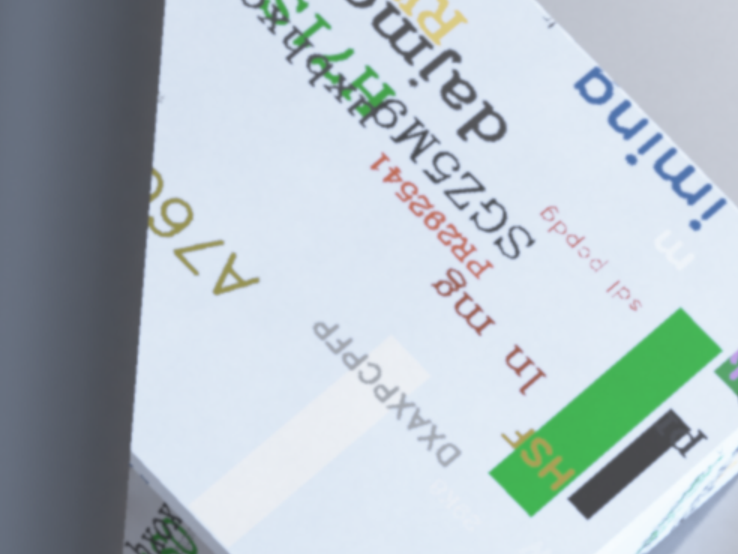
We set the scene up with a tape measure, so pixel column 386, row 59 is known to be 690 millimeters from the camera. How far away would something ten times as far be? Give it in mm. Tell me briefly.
It works out to 6900 mm.
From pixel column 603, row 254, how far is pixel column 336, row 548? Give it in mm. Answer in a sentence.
In the real scene, pixel column 603, row 254 and pixel column 336, row 548 are separated by 39 mm, point to point.
